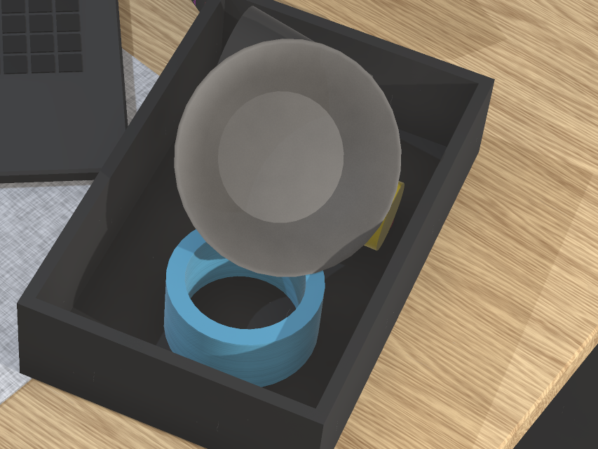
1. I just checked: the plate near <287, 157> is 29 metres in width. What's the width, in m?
I think there's been a mix-up: it looks like 0.15 metres, not 29 metres.
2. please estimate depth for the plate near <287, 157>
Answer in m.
Roughly 1.39 metres
